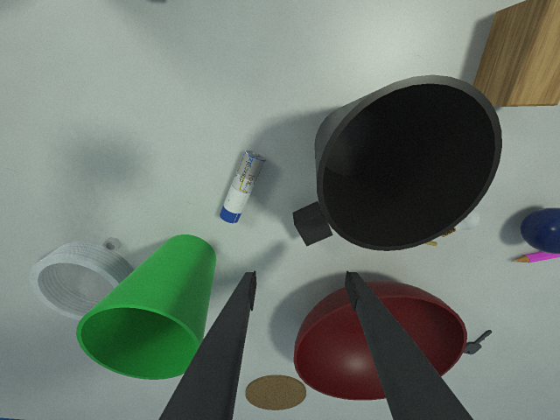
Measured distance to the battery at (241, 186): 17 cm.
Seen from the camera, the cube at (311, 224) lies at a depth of 18 cm.
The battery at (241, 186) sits 17 cm from the camera.
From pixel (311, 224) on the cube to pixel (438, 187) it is 9 cm.
